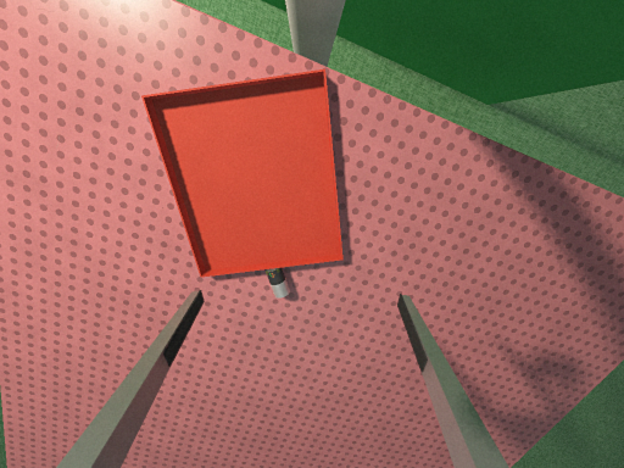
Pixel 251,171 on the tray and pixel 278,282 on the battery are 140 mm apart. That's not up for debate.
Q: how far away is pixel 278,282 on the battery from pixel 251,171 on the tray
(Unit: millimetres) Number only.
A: 140
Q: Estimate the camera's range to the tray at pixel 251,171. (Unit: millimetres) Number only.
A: 291
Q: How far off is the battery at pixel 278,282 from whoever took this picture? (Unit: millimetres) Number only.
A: 323
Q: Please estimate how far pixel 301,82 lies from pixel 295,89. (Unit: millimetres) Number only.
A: 9
